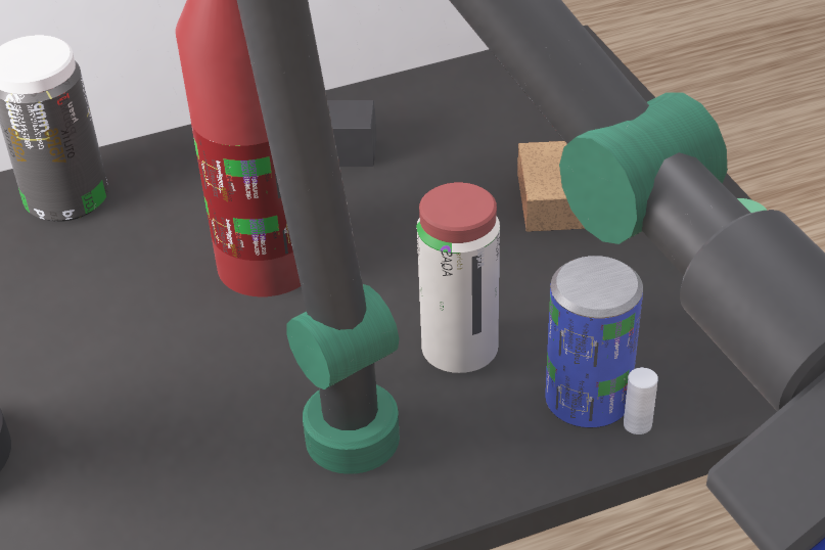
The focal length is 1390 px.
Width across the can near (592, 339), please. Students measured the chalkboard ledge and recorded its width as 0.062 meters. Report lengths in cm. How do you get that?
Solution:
Depth ≈ 101.1 cm
Edge pixels: (548, 339), (636, 344)
Size in the image = sqrt((636 - 548)^2 + (344 - 339)^2) = 88 px
Actual size = depth * size in the image / focal length = 101.1 * 88 / 1390 = 6.4 cm
